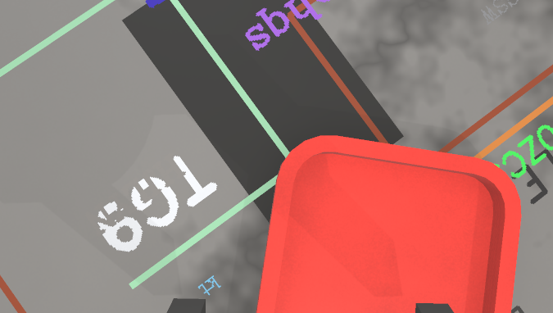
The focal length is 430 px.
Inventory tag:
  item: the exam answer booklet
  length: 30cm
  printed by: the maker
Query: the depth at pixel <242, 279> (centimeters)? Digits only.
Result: 16.5
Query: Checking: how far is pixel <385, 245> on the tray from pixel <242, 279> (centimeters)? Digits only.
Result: 5.6
